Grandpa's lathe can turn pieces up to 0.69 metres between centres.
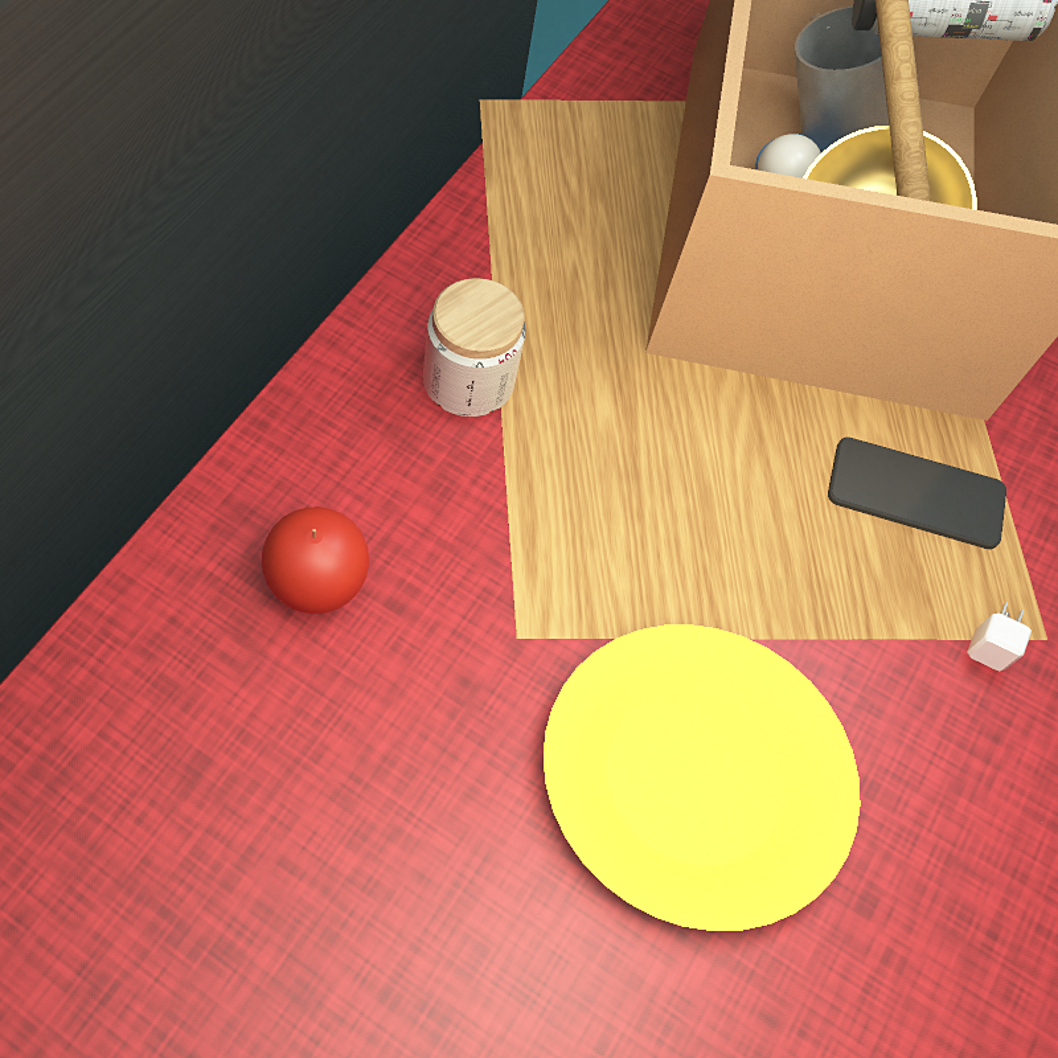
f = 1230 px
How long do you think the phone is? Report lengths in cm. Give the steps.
Distance from the camera: about 103.4 cm
Endpoints: (831, 468), (1003, 517)
Size in the image = sqrt((1003 - 831)^2 + (517 - 468)^2) = 179 px
True size = distance from the camera * size in the image / focal length = 103.4 * 179 / 1230 = 15.0 cm
